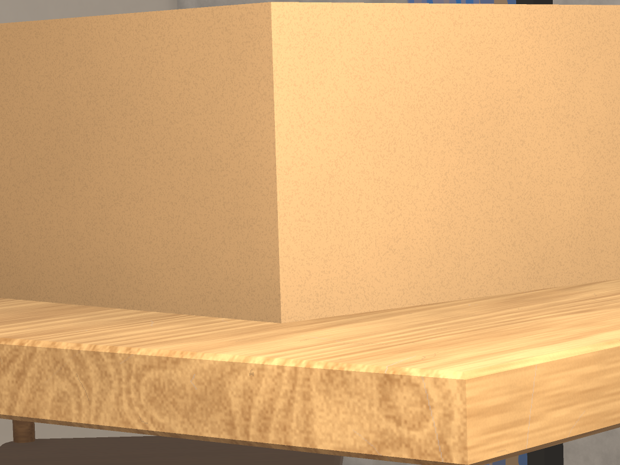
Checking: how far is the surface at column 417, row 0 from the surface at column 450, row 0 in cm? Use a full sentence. Taking depth into account, the surface at column 417, row 0 and the surface at column 450, row 0 are 5.2 cm apart.
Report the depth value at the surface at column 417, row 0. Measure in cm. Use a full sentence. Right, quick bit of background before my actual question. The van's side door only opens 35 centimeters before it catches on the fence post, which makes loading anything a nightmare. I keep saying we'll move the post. The camera is separated from the surface at column 417, row 0 by 272.1 cm.
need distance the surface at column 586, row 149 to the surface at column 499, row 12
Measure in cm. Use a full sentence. The distance from the surface at column 586, row 149 to the surface at column 499, row 12 is 7.9 cm.
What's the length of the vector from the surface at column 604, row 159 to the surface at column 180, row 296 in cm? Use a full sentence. From the surface at column 604, row 159 to the surface at column 180, row 296 it is 20.6 cm.
